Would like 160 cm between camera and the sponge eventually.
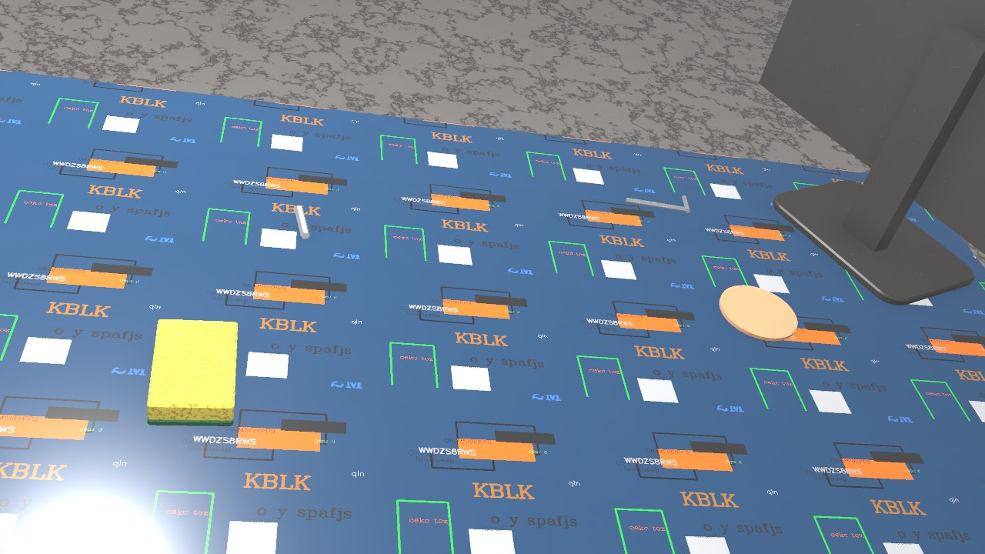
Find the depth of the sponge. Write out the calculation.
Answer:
Real size ≈ 6.6 cm
Edge pixels: (151, 371), (234, 375)
Apparent size = sqrt((234 - 151)^2 + (375 - 371)^2) = 83 px
Focal length ≈ 1010 px
Distance = focal length * real size / apparent size = 1010 * 6.6 / 83 = 80.3 cm
